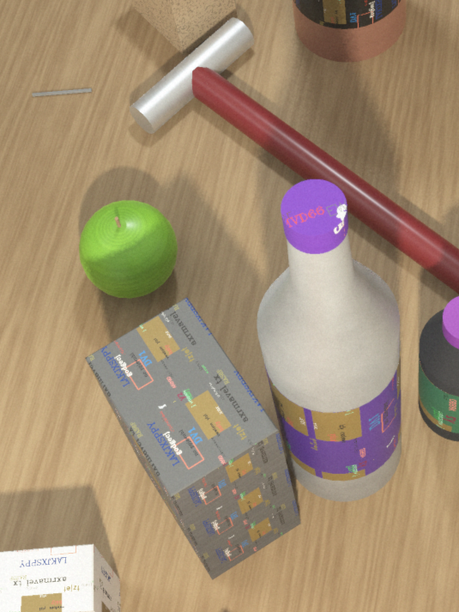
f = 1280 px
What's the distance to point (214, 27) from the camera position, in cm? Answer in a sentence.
Point (214, 27) sits about 101 cm away.

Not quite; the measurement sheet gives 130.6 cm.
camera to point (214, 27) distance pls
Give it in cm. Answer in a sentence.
That's given as 130.6 cm.

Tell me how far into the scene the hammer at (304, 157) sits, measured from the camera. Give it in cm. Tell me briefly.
Depth: 119.2 cm.

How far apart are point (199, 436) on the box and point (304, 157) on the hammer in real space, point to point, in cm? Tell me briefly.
39.6 cm

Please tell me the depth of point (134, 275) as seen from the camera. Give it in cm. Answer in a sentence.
The depth is 112.3 cm.

